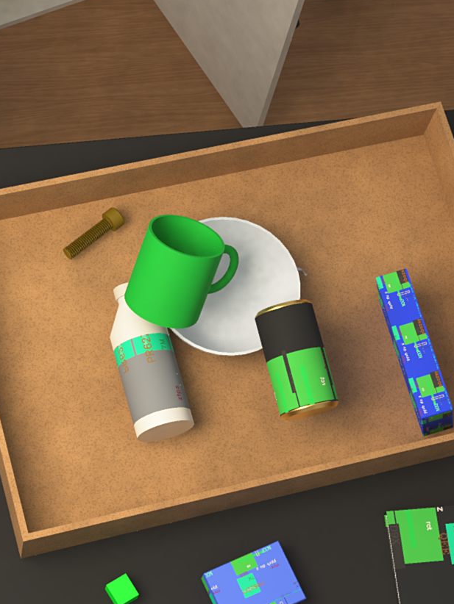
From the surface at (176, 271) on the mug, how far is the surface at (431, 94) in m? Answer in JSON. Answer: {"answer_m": 1.45}
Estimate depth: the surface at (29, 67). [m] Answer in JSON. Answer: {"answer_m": 3.38}
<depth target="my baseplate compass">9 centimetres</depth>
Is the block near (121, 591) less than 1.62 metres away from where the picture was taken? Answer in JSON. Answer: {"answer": false}
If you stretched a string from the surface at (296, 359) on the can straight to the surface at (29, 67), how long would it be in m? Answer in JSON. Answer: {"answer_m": 1.39}
